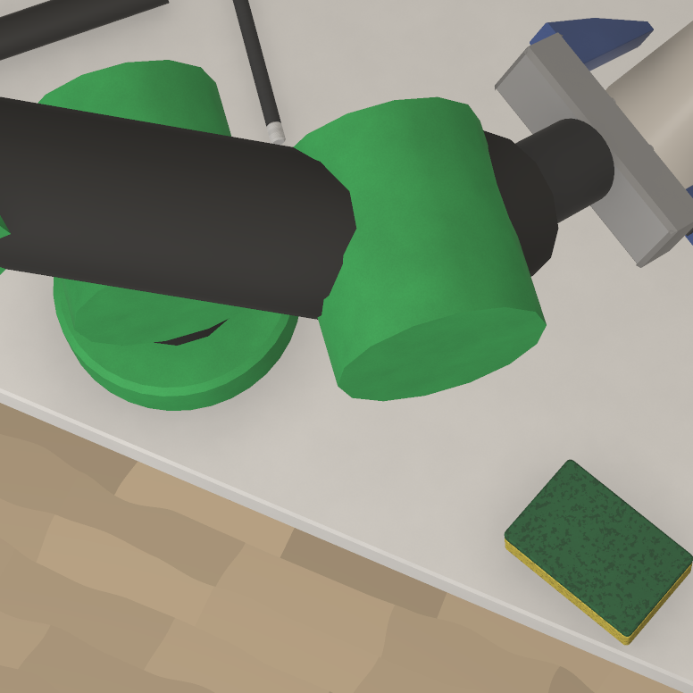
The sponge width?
0.06 meters

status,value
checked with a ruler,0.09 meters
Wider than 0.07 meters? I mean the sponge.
yes

